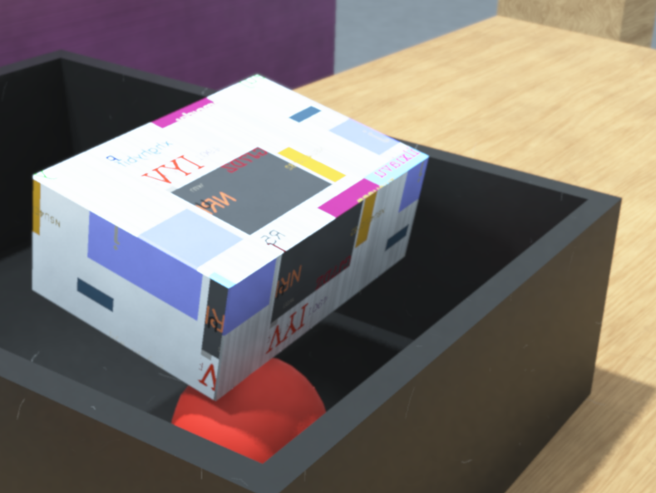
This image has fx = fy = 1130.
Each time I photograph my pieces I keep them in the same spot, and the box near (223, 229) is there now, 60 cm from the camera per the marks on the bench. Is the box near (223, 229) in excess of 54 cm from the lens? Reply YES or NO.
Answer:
YES
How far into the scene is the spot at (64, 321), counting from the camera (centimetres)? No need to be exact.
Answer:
85
